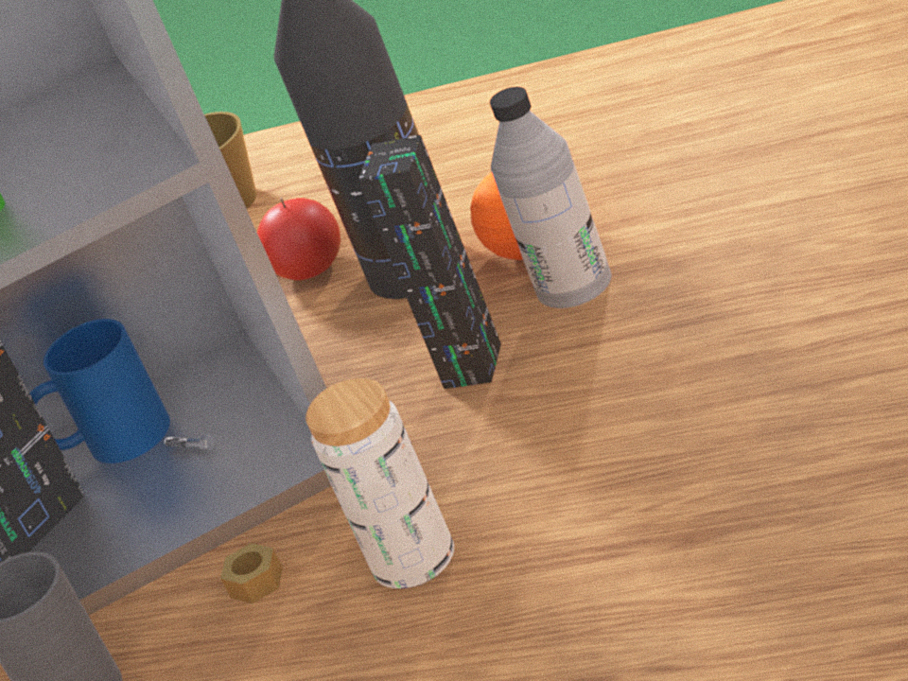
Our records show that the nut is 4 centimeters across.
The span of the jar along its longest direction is 14 centimeters.
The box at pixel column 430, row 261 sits 144 centimeters from the camera.
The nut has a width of 4 centimeters.
